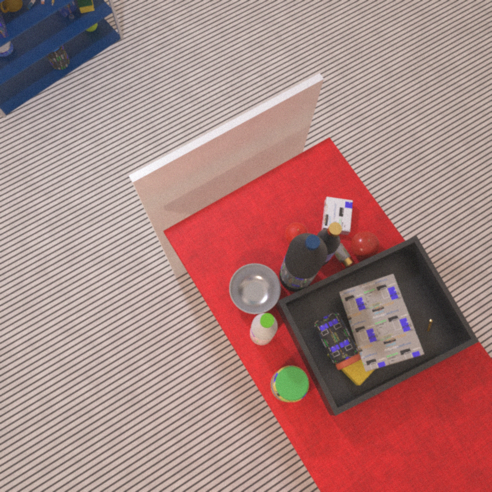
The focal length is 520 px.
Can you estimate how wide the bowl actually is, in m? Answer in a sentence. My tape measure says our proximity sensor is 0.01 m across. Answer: I'd put it at 0.13 m.
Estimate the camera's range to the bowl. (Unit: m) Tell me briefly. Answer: Approximately 1.366 m.
